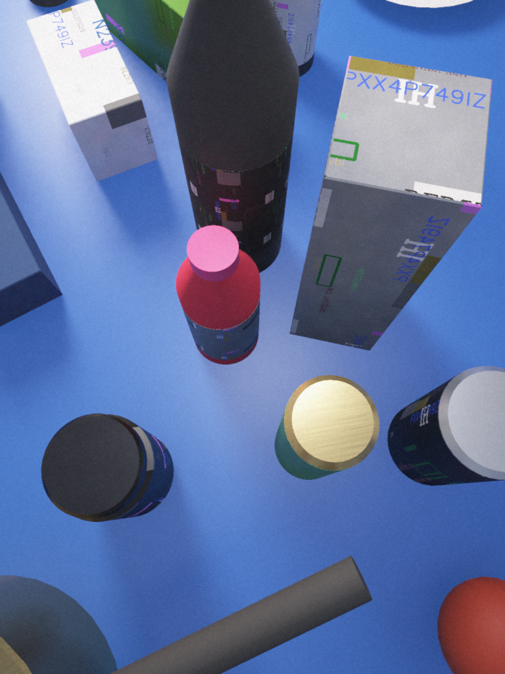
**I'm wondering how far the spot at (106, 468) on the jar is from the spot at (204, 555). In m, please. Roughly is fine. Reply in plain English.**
About 0.13 m, straight-line.

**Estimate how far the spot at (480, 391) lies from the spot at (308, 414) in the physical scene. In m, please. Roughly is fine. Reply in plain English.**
Estimated: 0.1 m.

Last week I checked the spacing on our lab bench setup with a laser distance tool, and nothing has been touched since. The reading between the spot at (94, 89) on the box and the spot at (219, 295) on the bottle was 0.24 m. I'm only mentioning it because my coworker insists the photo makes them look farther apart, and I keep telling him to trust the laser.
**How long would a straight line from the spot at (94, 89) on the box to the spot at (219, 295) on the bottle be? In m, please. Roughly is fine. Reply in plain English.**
It comes to 0.24 m.

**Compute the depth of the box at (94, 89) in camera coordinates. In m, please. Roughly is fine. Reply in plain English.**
0.41 m.

